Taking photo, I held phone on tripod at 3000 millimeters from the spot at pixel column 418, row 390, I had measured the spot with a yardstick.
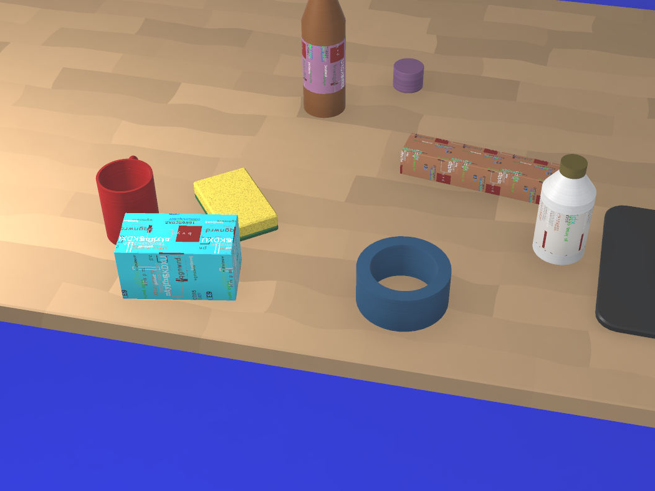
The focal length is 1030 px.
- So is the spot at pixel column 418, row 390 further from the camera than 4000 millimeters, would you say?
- No
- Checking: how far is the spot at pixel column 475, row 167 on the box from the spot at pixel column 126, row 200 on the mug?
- 583 millimeters
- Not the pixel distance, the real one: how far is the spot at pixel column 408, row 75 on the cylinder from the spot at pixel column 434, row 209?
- 360 millimeters
